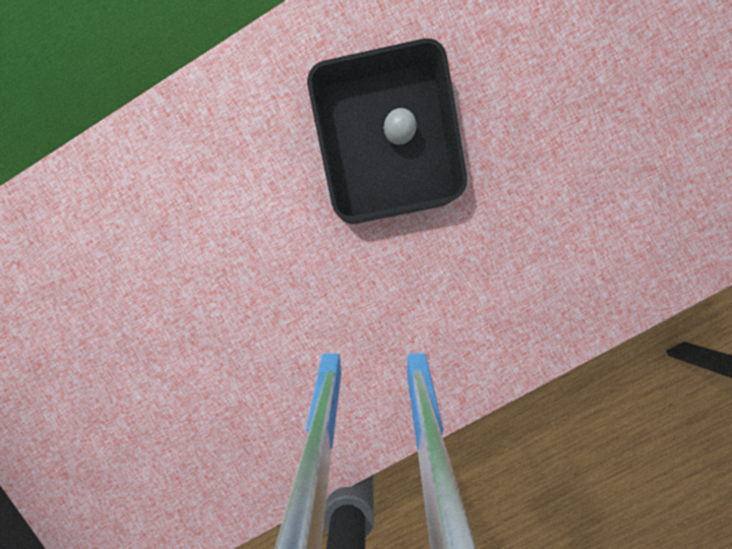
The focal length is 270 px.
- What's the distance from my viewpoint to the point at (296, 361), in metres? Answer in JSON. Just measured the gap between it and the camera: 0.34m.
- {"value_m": 0.34}
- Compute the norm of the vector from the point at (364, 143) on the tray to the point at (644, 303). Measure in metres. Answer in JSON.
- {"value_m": 0.381}
